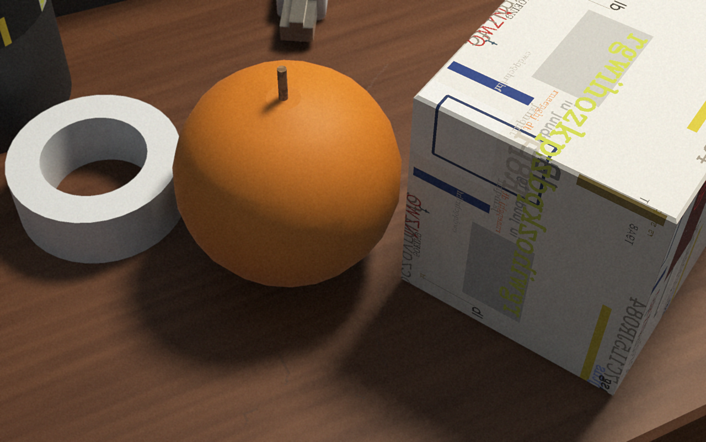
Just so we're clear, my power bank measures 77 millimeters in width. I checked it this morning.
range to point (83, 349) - 306 millimeters.
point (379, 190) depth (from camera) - 290 millimeters.
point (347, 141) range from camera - 283 millimeters.
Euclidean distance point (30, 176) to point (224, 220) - 74 millimeters.
